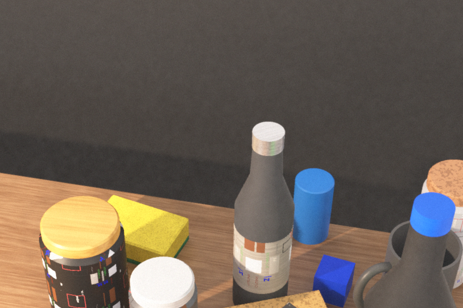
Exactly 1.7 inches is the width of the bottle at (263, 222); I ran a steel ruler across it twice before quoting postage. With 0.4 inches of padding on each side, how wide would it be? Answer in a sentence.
That comes to 2.5 inches.
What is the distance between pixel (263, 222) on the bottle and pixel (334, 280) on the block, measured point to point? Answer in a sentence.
Measured point to point, pixel (263, 222) on the bottle and pixel (334, 280) on the block are 3.9 inches apart.
